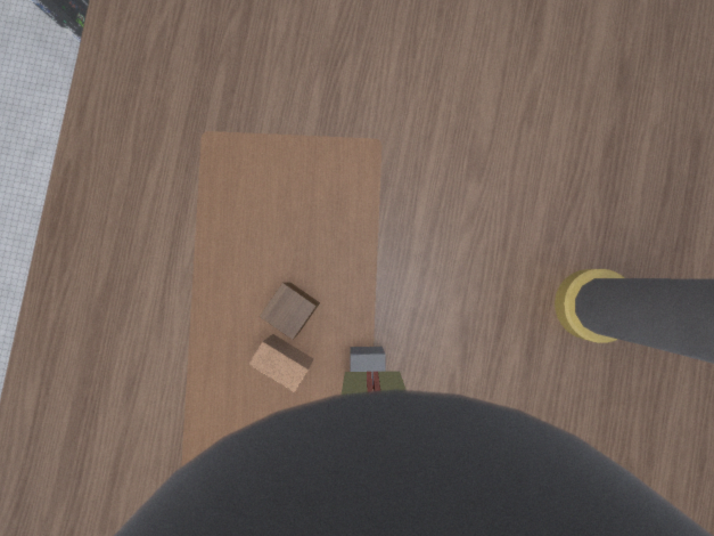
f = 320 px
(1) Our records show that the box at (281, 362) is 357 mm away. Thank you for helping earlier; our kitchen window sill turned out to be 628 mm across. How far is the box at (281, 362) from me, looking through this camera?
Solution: 357 mm
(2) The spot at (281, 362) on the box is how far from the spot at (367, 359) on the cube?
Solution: 95 mm
